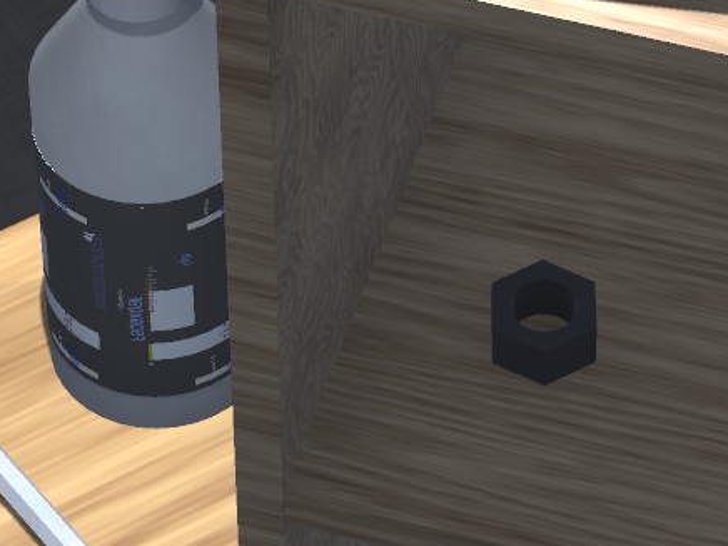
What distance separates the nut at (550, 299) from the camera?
Around 1.36 meters
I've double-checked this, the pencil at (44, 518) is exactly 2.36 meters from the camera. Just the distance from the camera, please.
2.36 meters
